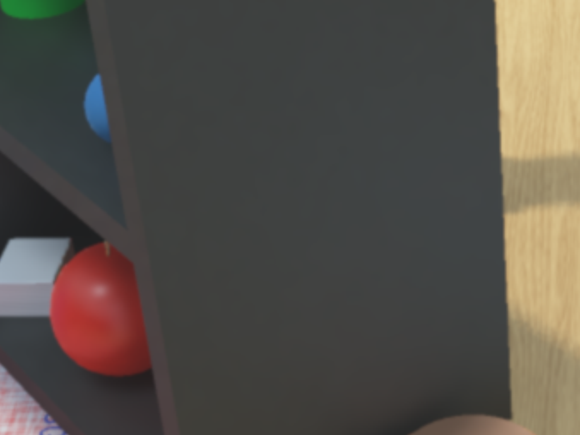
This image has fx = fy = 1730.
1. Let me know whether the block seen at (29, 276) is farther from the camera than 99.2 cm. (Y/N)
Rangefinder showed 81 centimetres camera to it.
N.
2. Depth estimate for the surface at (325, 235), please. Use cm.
63.4
